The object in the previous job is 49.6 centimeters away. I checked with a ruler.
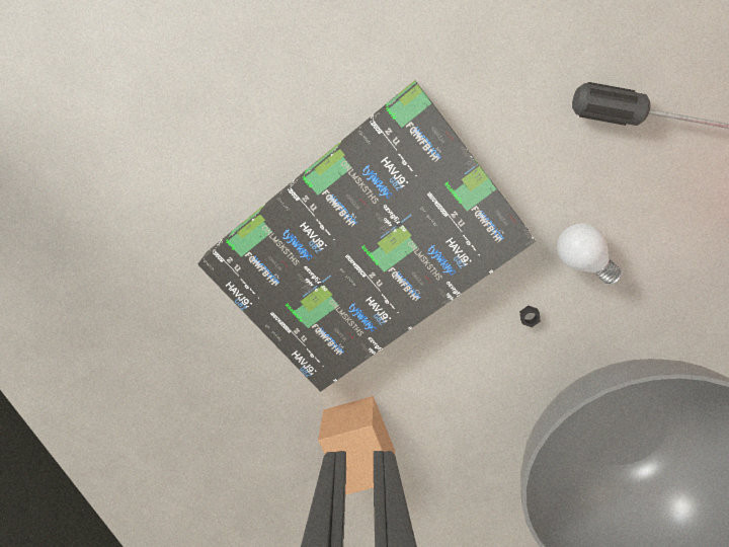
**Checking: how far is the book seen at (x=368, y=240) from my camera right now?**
Approximately 41.8 centimeters

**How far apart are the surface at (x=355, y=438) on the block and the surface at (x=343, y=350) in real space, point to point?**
Approximately 6.5 centimeters

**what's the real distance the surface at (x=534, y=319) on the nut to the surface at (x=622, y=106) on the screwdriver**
Approximately 15.5 centimeters

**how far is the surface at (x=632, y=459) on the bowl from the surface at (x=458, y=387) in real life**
Approximately 15 centimeters

